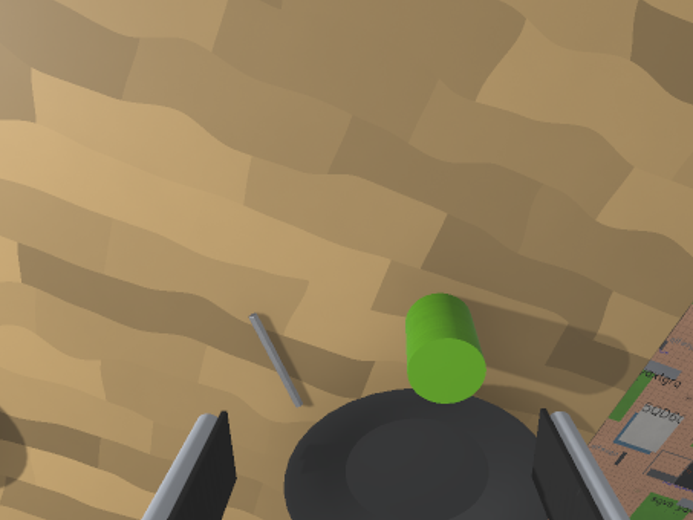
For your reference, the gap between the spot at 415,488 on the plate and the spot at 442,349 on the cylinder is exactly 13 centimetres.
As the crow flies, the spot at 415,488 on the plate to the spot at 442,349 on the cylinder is 13 centimetres.
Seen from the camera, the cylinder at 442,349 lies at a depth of 21 centimetres.
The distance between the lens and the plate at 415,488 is 29 centimetres.
